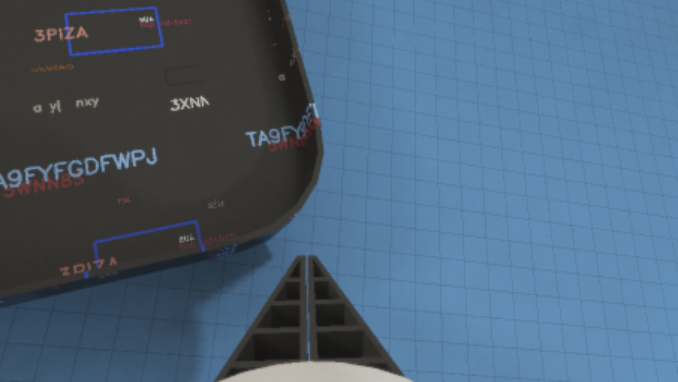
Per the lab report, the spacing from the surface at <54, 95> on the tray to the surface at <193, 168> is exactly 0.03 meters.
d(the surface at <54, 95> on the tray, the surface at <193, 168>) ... 0.03 meters
